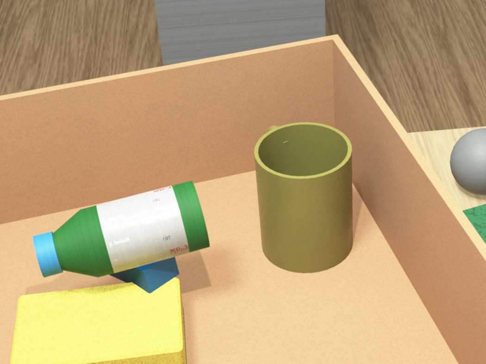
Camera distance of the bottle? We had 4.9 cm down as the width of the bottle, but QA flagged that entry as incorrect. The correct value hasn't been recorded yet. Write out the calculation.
Actual span: about 4.8 cm
Endpoints: (110, 201), (128, 268)
Apparent span = sqrt((128 - 110)^2 + (268 - 201)^2) = 69 px
Focal length: about 1020 px
Distance = focal length * actual span / apparent span = 1020 * 4.8 / 69 = 71.0 cm
